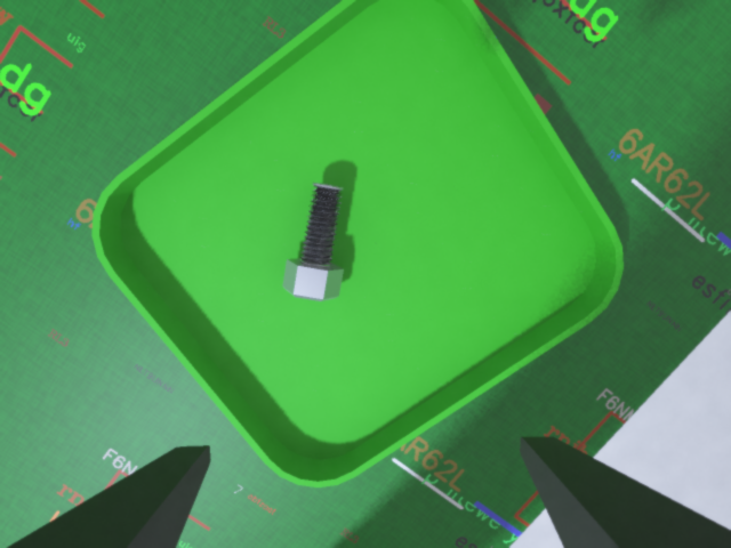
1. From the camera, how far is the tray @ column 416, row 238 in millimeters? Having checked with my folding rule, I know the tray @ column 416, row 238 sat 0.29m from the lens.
290
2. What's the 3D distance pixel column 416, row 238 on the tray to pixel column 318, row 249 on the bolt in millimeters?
60
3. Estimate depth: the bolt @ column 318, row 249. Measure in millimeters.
269
